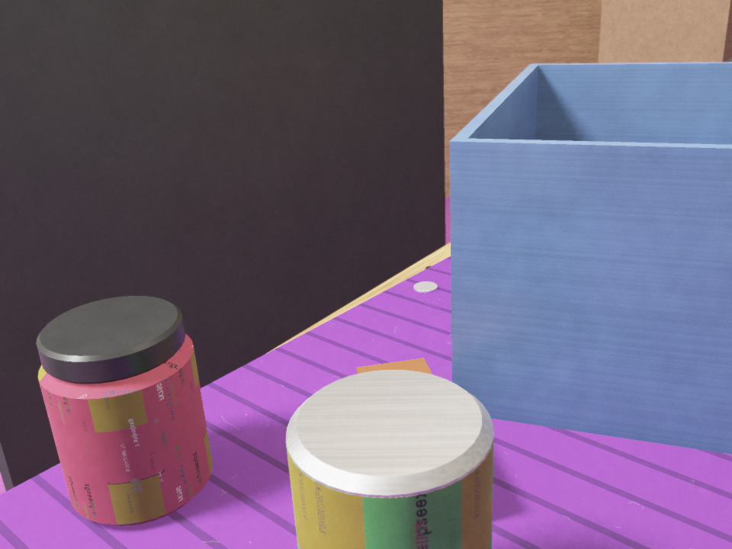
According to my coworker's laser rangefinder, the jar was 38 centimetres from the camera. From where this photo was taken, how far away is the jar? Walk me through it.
Depth = 38.0 cm (given)
So the depth is 38.0 cm.
